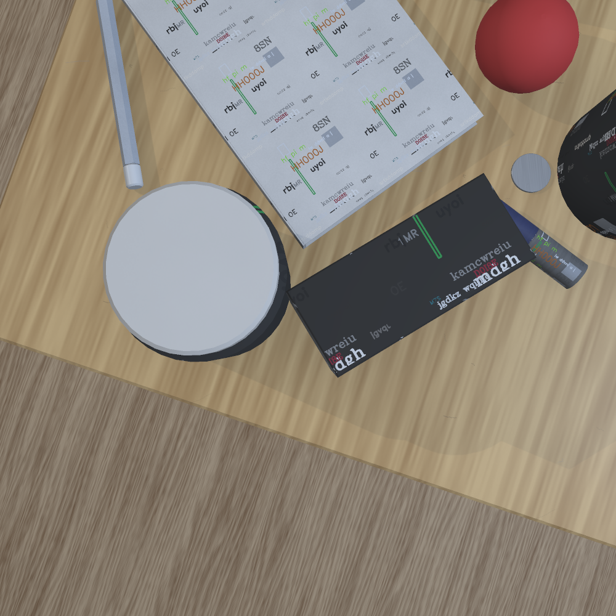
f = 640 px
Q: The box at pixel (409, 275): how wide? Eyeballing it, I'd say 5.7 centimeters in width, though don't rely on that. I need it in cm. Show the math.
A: Depth ≈ 29.7 cm
Edges: (384, 232), (435, 317)
Apparent size = sqrt((435 - 384)^2 + (317 - 232)^2) = 99 px
Real size = depth * apparent size / focal length = 29.7 * 99 / 640 = 4.6 cm
